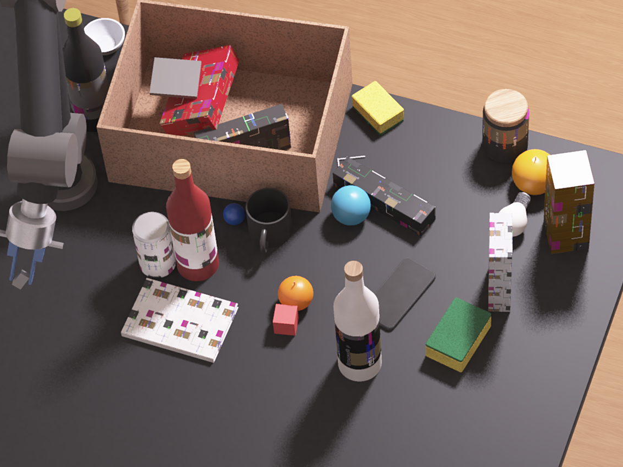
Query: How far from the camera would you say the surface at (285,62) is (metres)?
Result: Around 4.35 m.
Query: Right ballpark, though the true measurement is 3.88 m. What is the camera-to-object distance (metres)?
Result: Based on your figure, 3.88 m.
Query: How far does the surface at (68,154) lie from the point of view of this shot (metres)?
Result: The camera is 3.42 m from the surface at (68,154).
